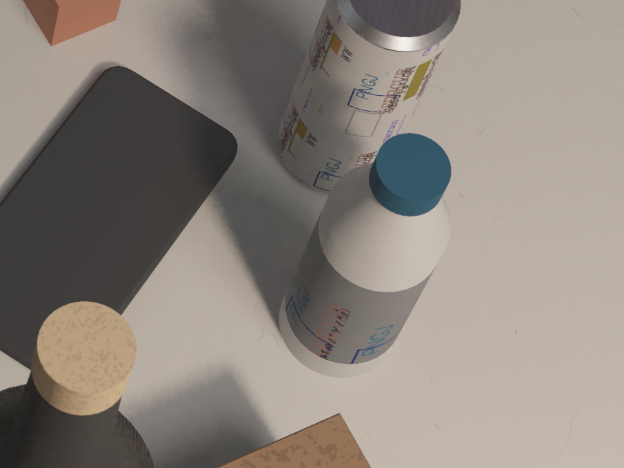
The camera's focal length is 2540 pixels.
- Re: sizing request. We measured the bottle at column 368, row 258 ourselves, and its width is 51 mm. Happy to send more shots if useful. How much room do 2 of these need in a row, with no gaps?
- That would be 102 mm.
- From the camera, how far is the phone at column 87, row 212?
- The depth is 1118 mm.
